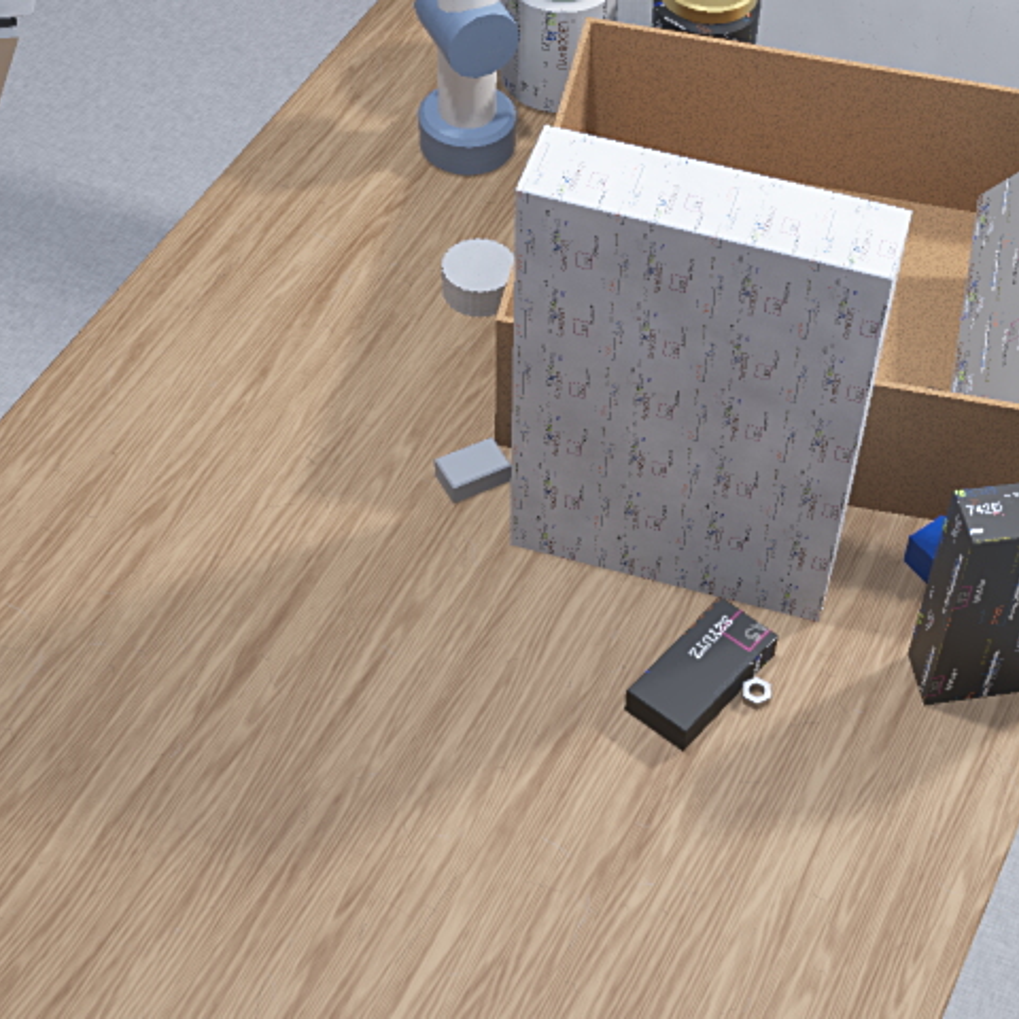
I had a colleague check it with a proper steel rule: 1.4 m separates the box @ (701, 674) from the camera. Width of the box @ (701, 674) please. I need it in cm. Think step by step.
Distance = 140.0 cm (as stated)
Opposite edges: (673, 646), (730, 700)
Apparent span = sqrt((730 - 673)**2 + (700 - 646)**2) = 79 px
Focal length ~ 2090 px
Actual span = distance * apparent span / focal length = 140.0 * 79 / 2090 = 5.3 cm
